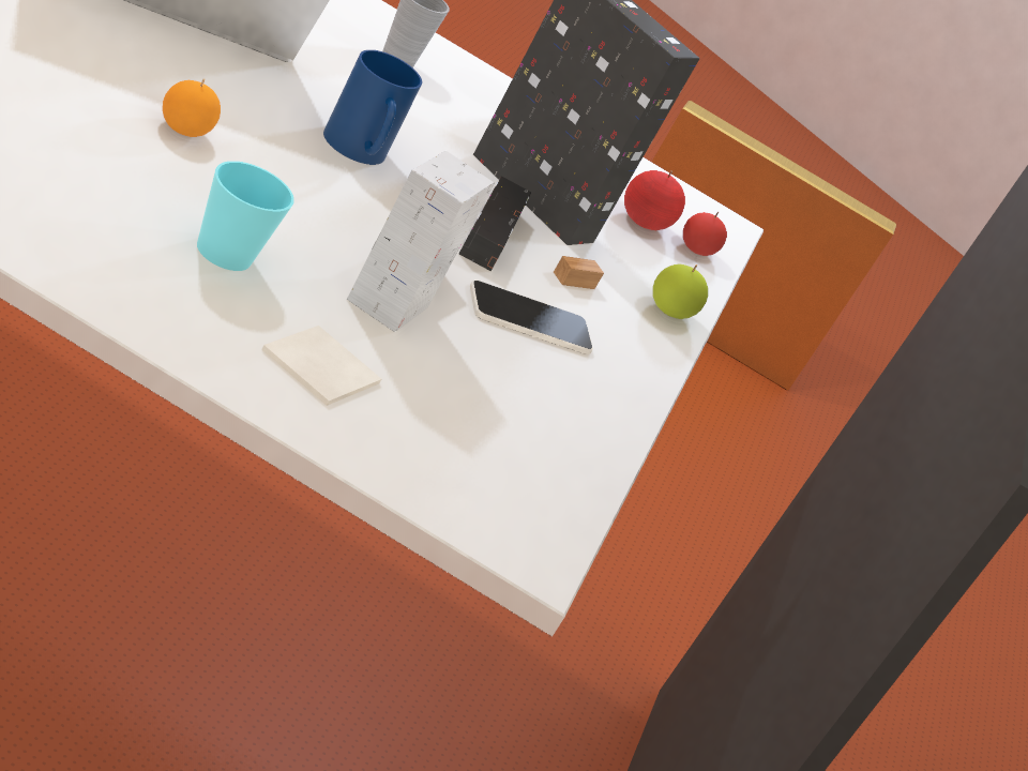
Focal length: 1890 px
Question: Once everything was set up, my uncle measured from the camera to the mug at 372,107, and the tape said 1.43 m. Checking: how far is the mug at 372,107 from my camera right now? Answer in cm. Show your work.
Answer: Distance = 143.0 cm (given)
Answer: 143.0 cm
